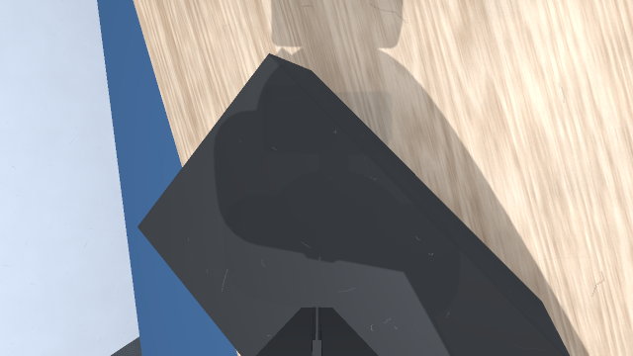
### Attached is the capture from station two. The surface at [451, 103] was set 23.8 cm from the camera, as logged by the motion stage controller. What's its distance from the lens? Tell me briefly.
The stated value is 23.8 cm.

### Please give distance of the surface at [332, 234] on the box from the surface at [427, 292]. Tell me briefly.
I get 5.9 cm.

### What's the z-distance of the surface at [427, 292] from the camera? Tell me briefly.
That's 19.1 cm.

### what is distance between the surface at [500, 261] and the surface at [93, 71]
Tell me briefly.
I get 70.3 cm.

